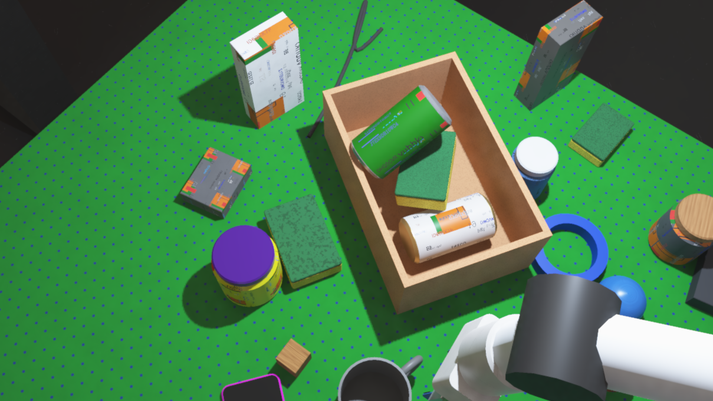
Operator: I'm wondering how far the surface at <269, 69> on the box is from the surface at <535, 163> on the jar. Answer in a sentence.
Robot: That's roughly 38.7 cm.
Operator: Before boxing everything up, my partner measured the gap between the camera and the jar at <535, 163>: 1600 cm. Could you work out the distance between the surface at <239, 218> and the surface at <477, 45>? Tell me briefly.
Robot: Roughly 48.6 cm.
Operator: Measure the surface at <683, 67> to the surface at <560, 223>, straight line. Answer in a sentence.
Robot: I get 153 cm.
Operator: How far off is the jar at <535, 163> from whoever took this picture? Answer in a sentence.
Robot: Roughly 91.9 cm. The 1600 cm figure must have the wrong number or unit.
